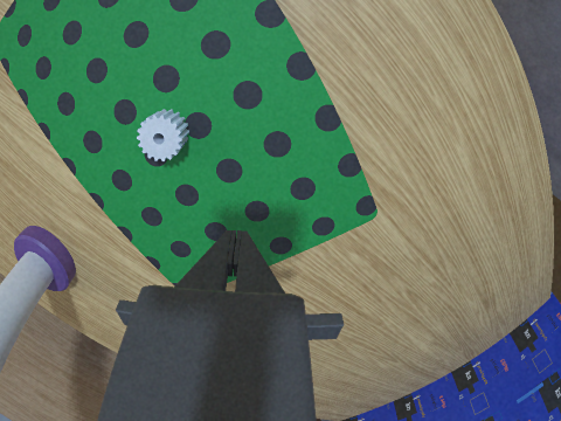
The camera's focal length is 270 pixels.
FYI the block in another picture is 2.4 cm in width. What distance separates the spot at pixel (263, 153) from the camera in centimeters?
19.7 cm

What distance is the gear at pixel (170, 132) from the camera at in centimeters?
16.3 cm

